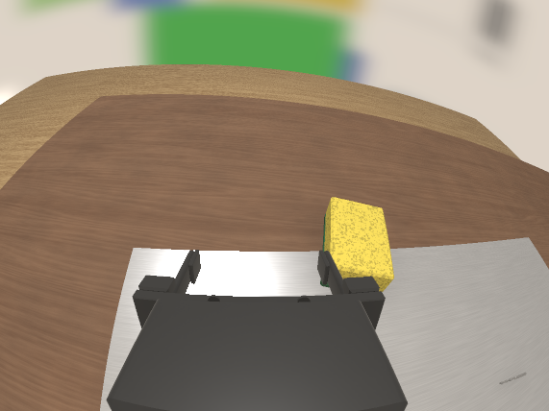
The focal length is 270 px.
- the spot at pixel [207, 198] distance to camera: 0.281 meters
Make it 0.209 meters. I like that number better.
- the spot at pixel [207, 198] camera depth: 0.281 meters
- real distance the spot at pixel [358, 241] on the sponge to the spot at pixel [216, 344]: 0.177 meters
